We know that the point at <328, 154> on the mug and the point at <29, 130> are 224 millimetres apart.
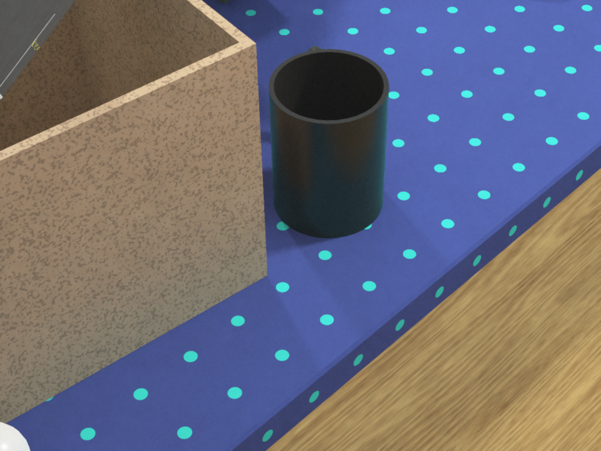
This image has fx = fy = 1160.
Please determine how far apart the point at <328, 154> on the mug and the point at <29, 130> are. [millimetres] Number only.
224
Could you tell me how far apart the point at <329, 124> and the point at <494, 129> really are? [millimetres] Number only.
178
